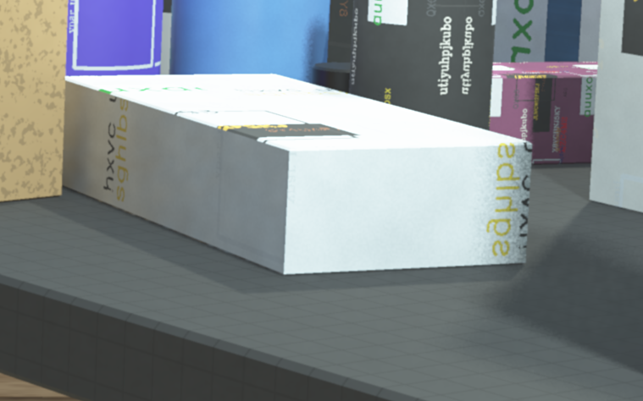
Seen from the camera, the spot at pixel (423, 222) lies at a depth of 88 centimeters.
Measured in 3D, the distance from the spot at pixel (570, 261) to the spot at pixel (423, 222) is 6 centimeters.
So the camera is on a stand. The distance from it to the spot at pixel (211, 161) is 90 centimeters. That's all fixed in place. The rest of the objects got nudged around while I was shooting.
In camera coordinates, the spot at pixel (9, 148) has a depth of 97 centimeters.
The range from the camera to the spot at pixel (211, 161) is 90 centimeters.
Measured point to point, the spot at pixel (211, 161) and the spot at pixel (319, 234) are 6 centimeters apart.
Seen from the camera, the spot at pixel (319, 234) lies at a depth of 86 centimeters.
